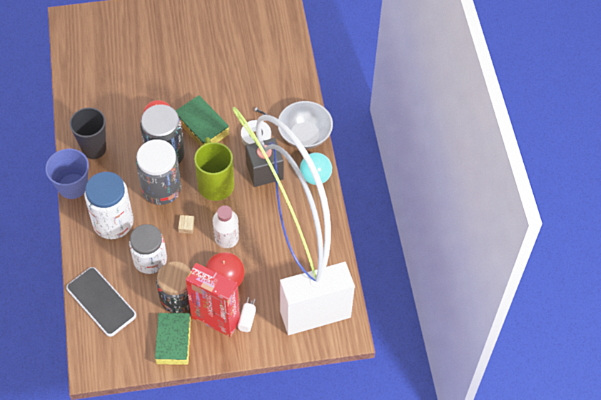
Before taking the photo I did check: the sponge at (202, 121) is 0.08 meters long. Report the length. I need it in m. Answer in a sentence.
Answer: The longest visible dimension of the sponge at (202, 121) is 0.08 meters.
